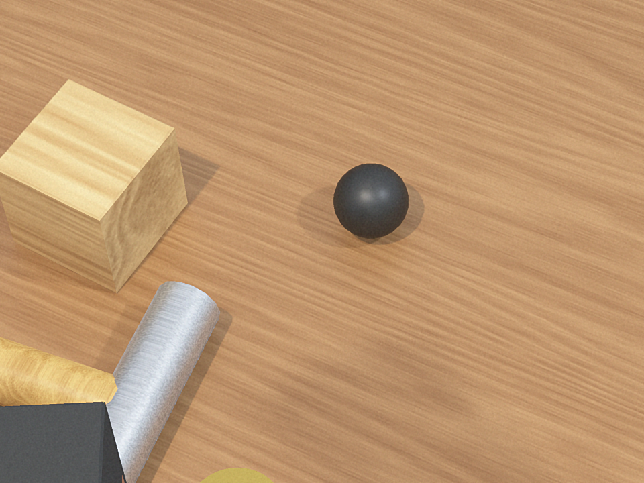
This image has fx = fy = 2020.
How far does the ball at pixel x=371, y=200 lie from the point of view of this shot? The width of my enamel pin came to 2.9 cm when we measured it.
Somewhere near 81.1 cm.

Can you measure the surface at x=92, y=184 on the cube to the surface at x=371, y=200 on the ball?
roughly 11.2 cm

